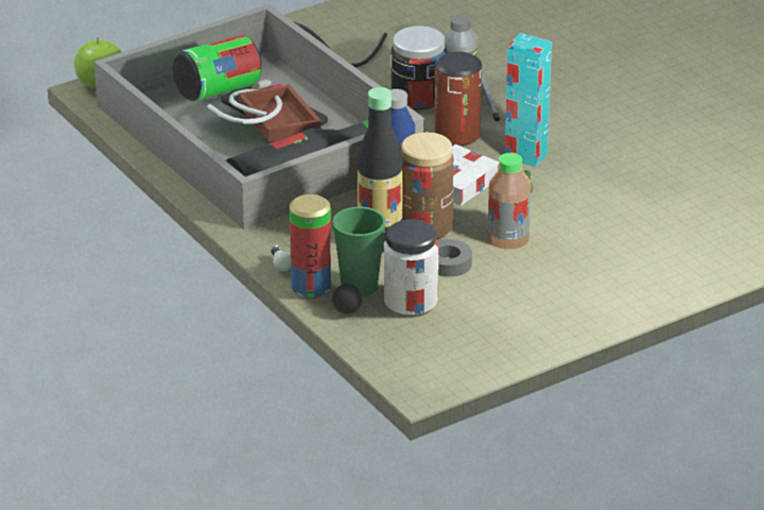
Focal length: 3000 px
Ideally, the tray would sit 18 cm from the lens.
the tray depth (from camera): 426 cm
